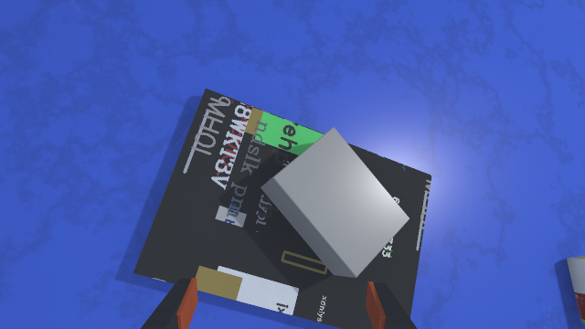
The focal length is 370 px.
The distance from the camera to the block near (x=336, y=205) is 8.2 inches.
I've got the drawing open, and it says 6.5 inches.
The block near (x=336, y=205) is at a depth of 6.5 inches.
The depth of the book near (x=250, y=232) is 7 inches.
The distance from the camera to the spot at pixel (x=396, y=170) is 8.2 inches.
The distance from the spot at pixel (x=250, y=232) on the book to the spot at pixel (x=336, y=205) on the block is 1.7 inches.
